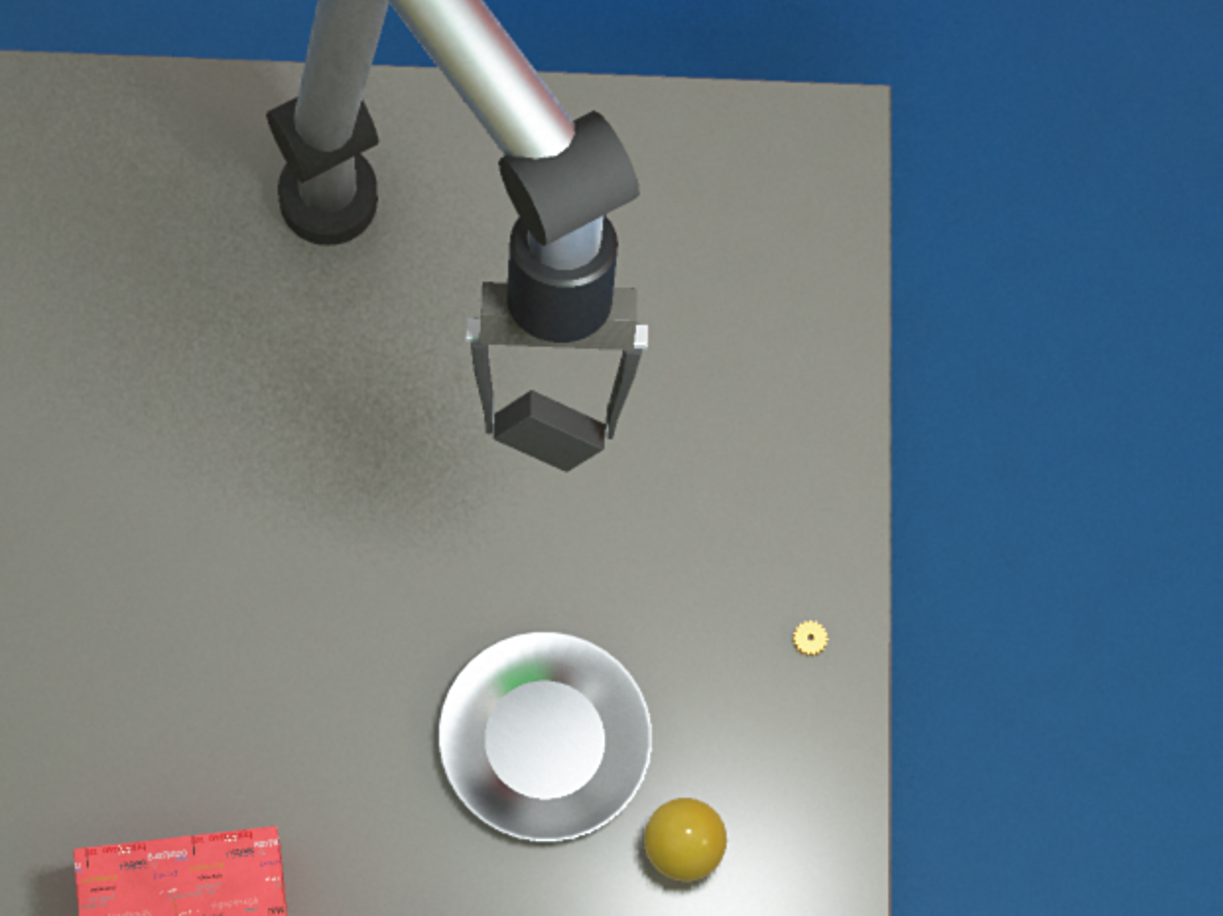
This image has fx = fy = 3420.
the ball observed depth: 2.7 m.
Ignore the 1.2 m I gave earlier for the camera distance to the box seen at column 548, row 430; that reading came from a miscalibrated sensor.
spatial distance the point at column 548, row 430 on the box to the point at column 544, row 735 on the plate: 0.4 m.
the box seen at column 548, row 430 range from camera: 2.5 m.
